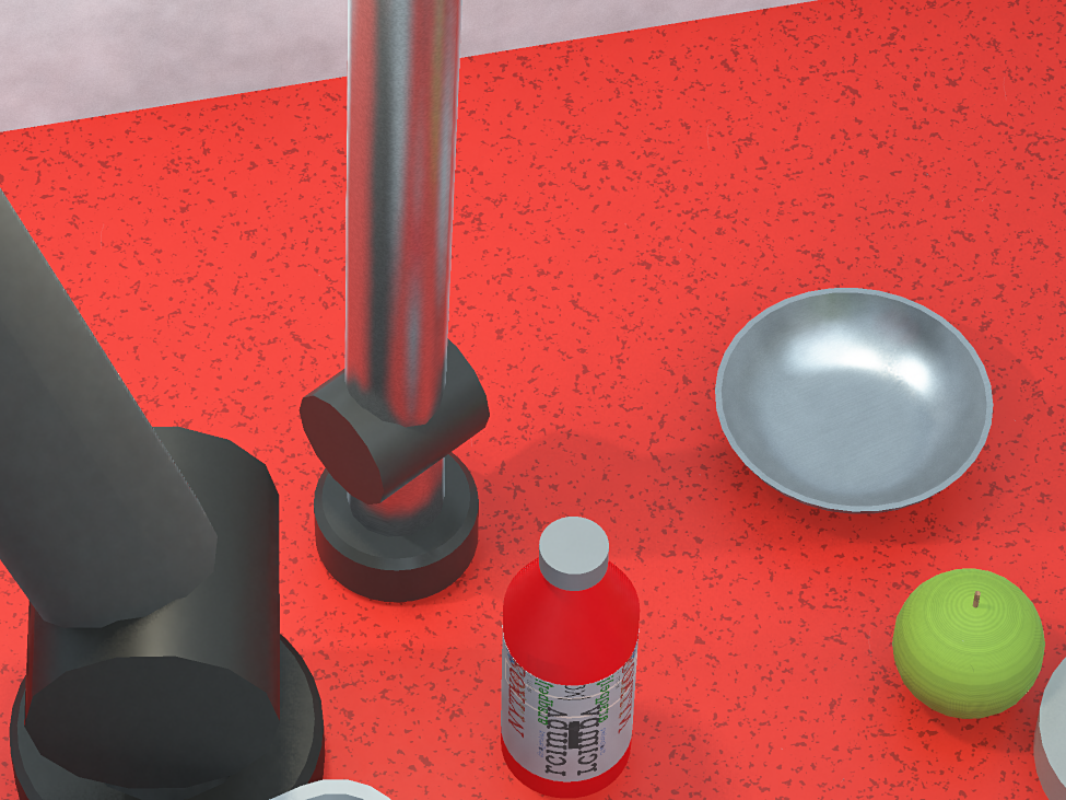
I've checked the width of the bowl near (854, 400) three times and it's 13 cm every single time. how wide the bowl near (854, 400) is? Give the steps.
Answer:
Physical span = 13.0 cm, as given
Answer: 13.0 cm
